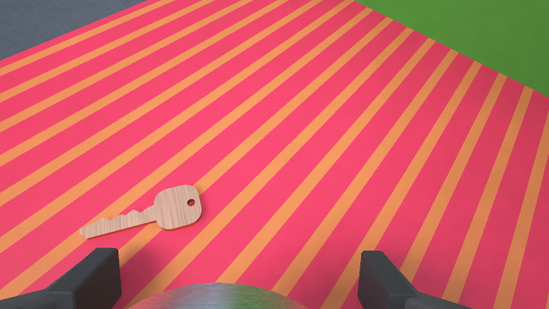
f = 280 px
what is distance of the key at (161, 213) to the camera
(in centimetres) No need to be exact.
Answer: about 14 centimetres
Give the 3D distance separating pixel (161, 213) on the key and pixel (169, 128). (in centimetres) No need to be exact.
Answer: about 6 centimetres
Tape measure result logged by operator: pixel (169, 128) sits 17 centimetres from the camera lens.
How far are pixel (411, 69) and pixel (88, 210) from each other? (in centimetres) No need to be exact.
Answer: about 24 centimetres
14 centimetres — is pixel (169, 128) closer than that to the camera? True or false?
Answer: false
